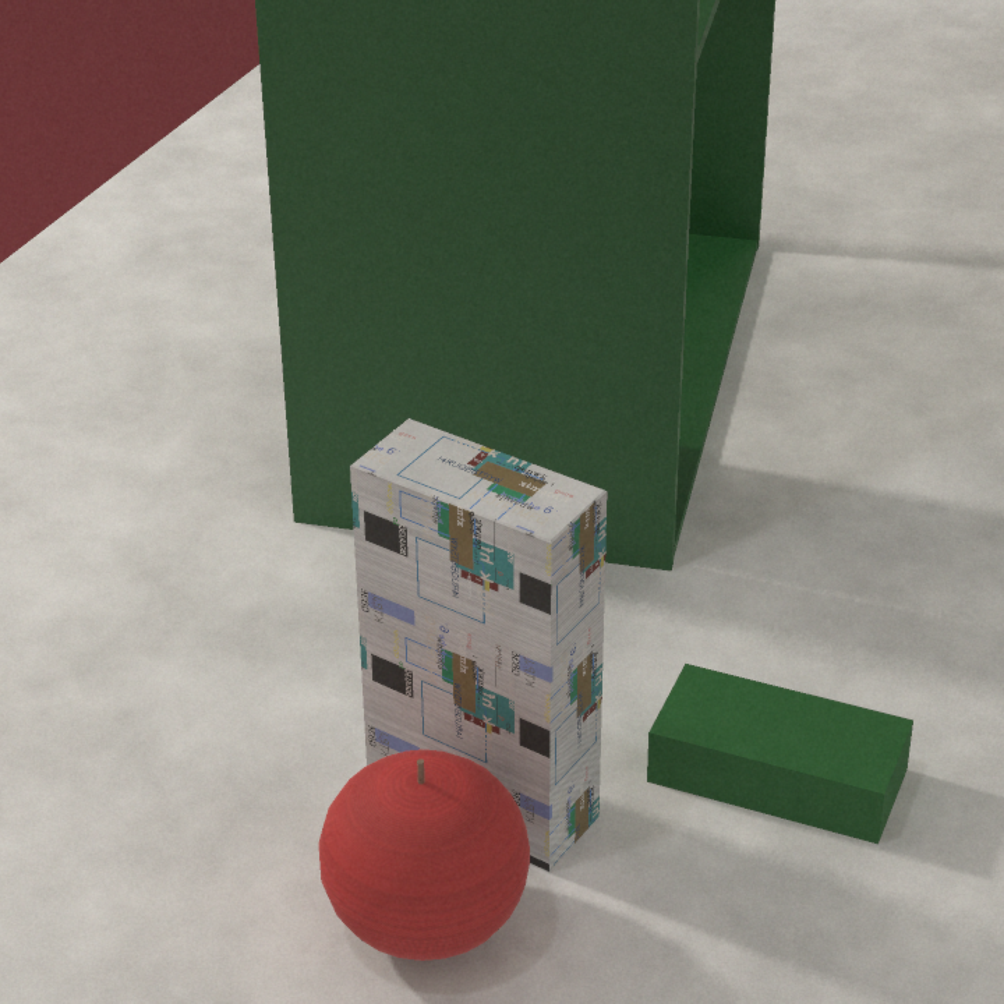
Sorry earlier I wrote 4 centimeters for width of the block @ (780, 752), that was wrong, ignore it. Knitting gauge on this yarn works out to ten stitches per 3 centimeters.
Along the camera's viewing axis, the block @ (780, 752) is 91 centimeters out.
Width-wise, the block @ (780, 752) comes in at 5 centimeters.
